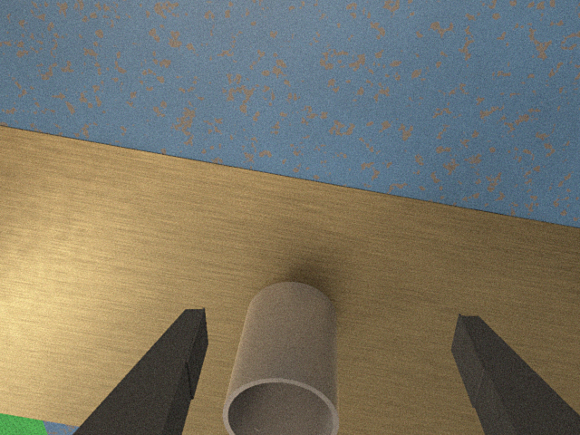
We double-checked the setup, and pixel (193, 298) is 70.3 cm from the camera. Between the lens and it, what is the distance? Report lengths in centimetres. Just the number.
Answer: 70.3
